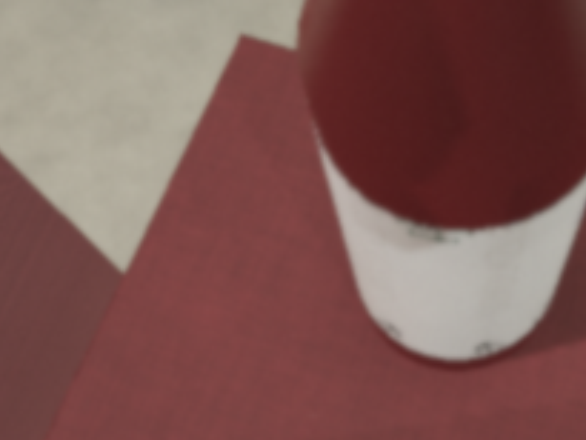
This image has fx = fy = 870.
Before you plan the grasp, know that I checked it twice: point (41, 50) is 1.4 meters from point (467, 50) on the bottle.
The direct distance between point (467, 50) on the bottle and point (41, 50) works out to 1.4 meters.
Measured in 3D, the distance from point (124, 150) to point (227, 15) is 0.266 meters.
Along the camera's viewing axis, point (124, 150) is 1.346 meters out.
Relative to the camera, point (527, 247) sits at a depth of 0.157 meters.
